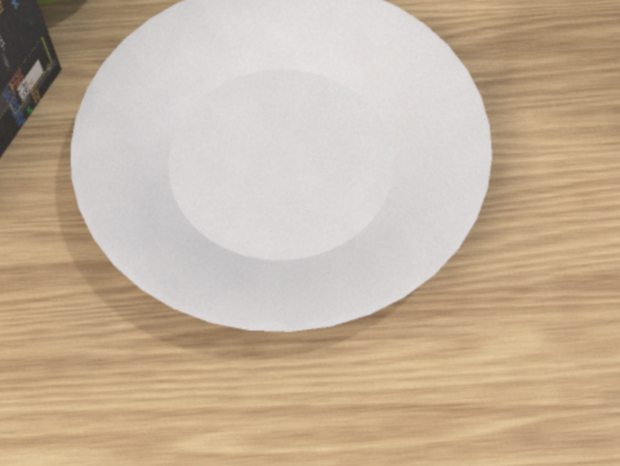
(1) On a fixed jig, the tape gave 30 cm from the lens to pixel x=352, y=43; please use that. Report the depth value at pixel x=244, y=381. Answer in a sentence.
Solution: The camera is 25.6 cm from pixel x=244, y=381.
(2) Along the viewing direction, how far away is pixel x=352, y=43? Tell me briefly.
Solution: 30 cm from the camera.
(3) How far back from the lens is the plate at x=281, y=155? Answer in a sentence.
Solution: It's 28.7 cm away.
